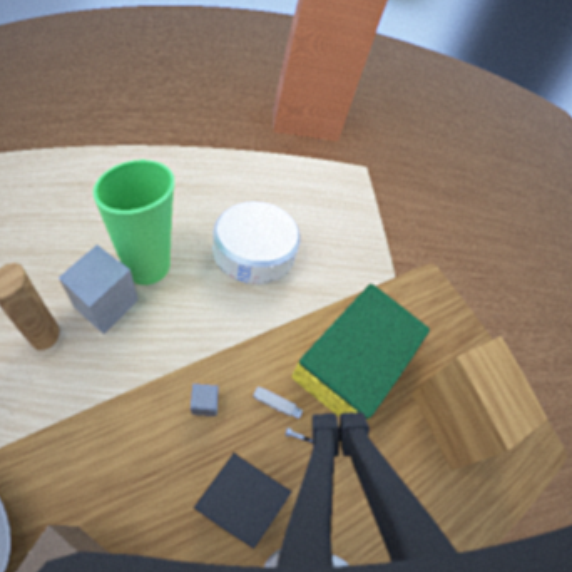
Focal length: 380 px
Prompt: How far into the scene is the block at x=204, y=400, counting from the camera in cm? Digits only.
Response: 27.1

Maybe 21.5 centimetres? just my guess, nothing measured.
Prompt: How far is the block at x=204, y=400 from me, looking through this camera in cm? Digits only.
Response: 27.1

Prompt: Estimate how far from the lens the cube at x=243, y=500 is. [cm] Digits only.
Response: 21

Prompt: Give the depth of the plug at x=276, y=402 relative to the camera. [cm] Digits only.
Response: 29.5

